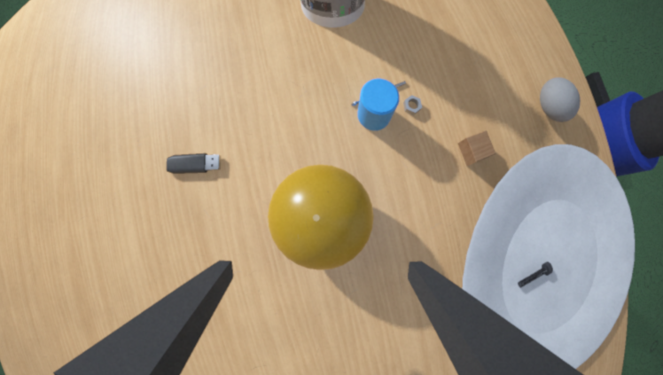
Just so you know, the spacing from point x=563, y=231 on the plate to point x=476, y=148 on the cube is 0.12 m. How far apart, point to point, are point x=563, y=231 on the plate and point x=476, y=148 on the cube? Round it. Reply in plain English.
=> The segment joining point x=563, y=231 on the plate and point x=476, y=148 on the cube has a length of 0.12 m.
